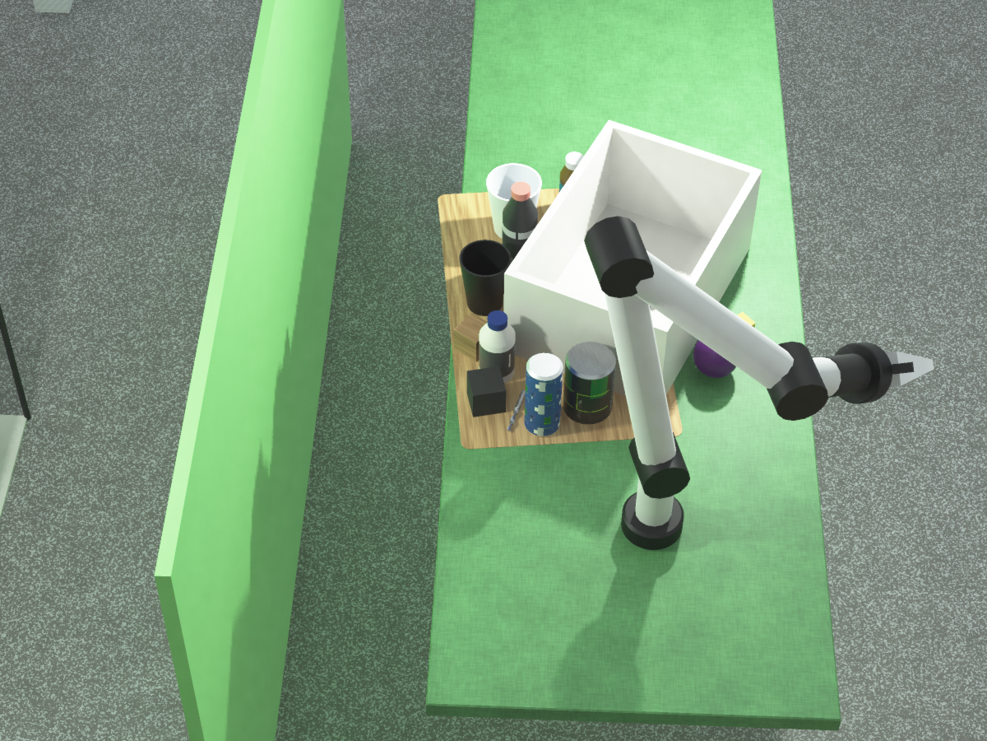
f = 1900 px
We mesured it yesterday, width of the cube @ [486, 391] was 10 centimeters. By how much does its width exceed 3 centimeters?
7 centimeters

